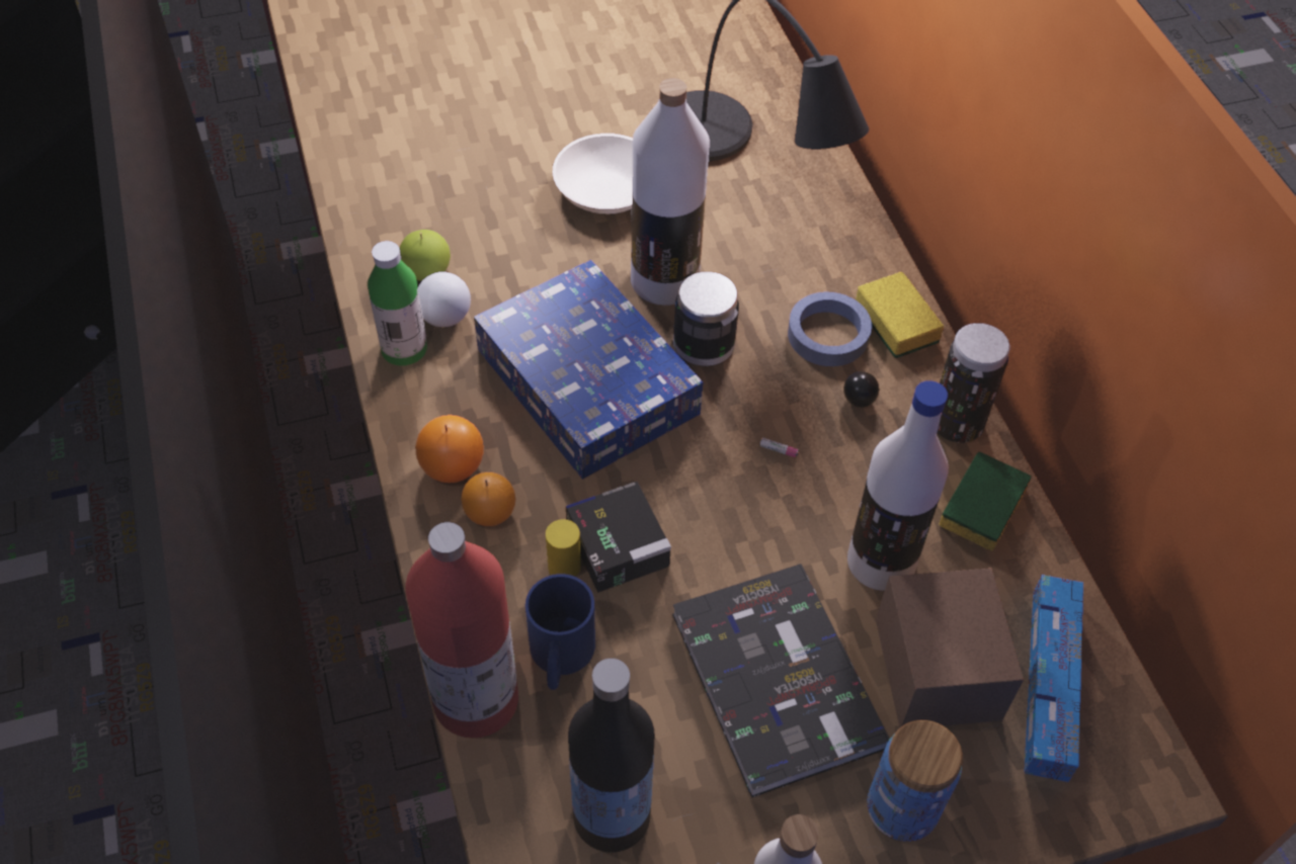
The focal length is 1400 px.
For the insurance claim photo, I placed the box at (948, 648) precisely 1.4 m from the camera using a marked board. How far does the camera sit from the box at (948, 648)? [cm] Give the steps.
Depth = 140.0 cm, as given
Answer: 140.0 cm
